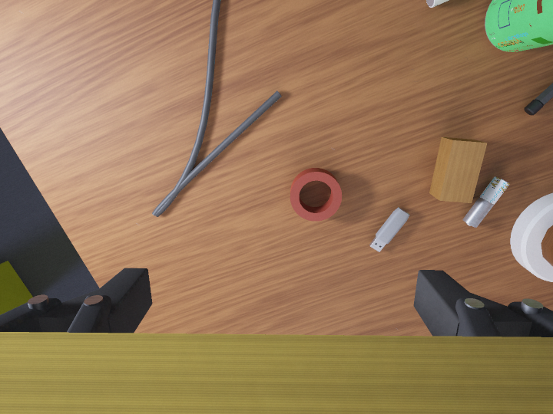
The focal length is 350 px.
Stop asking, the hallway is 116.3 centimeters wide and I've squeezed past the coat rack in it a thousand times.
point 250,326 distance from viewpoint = 39.8 centimeters.
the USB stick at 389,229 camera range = 34.2 centimeters.
